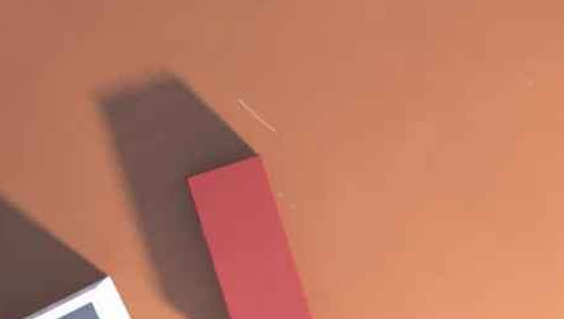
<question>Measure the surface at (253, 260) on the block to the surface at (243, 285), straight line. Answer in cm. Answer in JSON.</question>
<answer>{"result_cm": 1.7}</answer>
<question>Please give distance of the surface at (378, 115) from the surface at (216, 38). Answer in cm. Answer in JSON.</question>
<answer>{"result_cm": 11.6}</answer>
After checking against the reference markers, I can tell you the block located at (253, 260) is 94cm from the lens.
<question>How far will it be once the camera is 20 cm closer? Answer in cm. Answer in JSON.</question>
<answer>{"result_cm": 74}</answer>
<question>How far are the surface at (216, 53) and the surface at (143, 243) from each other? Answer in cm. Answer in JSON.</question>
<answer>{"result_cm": 13.1}</answer>
